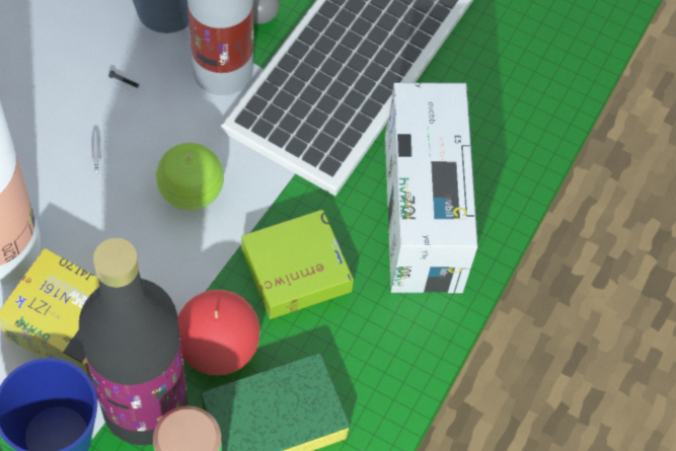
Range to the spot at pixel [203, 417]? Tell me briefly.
Somewhere near 1110 mm.
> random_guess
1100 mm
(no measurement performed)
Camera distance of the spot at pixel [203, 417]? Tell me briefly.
I'd estimate 1110 mm.
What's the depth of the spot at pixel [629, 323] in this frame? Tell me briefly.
Maybe 2169 mm.
